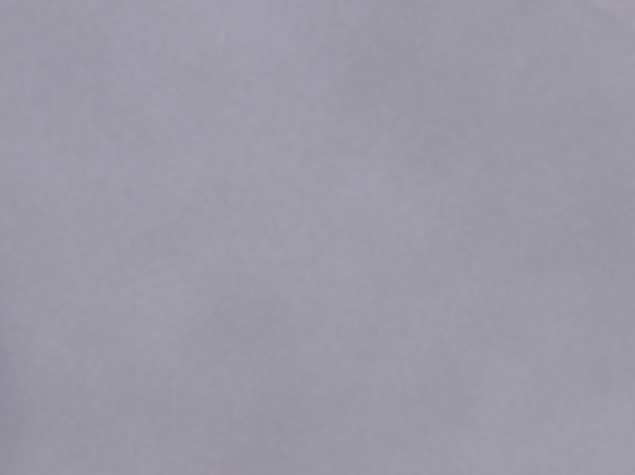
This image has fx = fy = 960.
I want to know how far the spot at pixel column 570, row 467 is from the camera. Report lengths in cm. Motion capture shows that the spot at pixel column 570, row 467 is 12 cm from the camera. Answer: 12 cm
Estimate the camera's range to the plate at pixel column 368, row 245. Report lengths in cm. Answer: 10.8 cm
